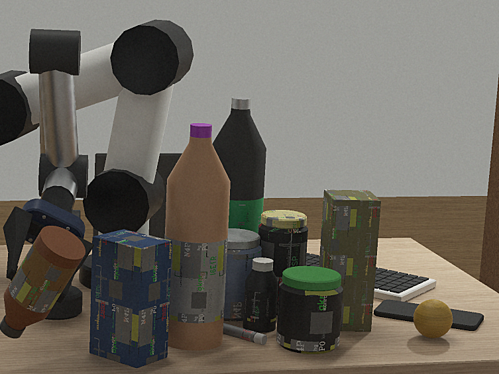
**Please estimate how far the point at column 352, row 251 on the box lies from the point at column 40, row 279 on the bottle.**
1.8 ft

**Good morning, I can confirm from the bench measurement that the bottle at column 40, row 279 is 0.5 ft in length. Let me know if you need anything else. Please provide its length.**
0.5 ft

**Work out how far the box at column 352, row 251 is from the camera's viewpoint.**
6.3 ft

